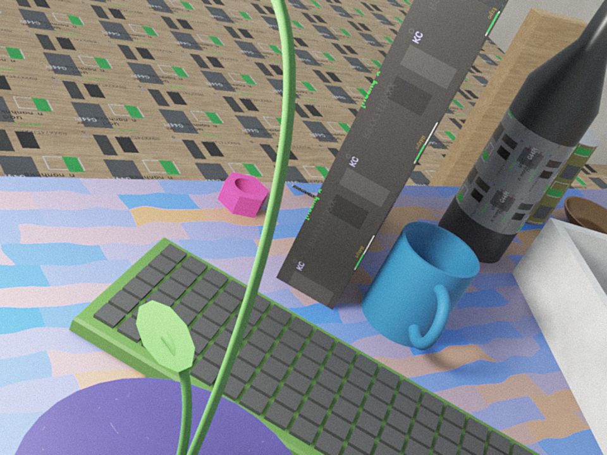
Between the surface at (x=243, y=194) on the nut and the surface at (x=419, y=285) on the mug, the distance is 18 centimetres.
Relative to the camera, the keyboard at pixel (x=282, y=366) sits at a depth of 59 centimetres.
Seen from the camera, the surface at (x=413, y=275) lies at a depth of 66 centimetres.
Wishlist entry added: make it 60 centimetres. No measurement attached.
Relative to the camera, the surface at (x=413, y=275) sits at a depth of 66 centimetres.
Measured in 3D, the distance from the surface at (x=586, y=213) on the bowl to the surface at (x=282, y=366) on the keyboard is 62 centimetres.
